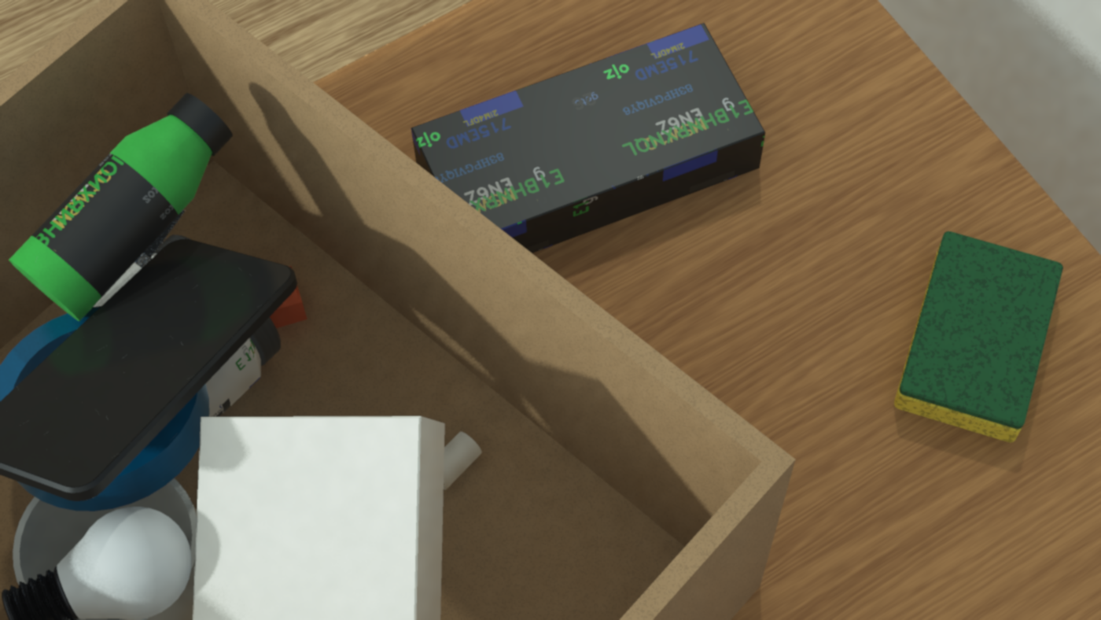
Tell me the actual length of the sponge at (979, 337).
close to 10.3cm
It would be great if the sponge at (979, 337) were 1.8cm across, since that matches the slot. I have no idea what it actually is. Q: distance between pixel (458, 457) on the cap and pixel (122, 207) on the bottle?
Roughly 21.6cm.
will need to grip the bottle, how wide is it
It measures about 4.2cm.
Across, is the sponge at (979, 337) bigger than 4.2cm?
Yes
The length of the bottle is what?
Around 11.5cm, longest side.
